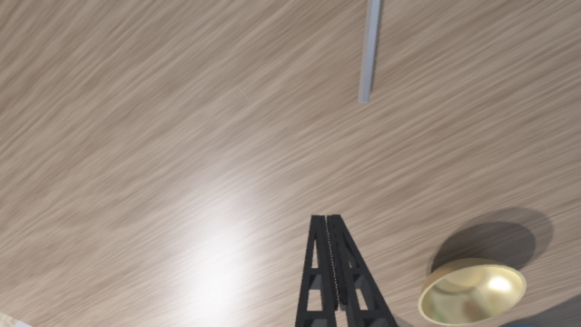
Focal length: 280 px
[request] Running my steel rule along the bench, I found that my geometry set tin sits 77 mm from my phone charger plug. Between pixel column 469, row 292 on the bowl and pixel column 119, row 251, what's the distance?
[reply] 350 mm
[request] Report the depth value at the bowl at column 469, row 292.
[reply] 294 mm
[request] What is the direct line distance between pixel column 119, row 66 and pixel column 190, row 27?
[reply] 52 mm
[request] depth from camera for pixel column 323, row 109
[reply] 191 mm
